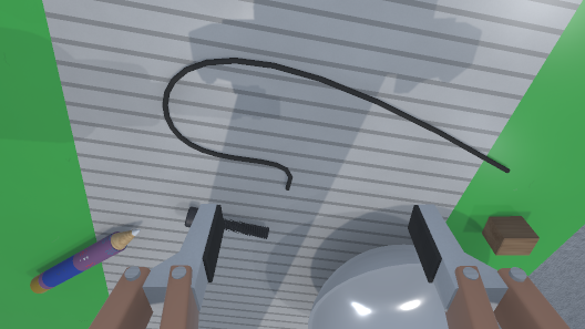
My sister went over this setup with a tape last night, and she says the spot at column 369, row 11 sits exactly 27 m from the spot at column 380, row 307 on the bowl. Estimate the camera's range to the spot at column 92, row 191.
About 24.4 cm.
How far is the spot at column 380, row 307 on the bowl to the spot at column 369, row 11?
About 26.8 cm, going by the photo. Is 27 m a typo?
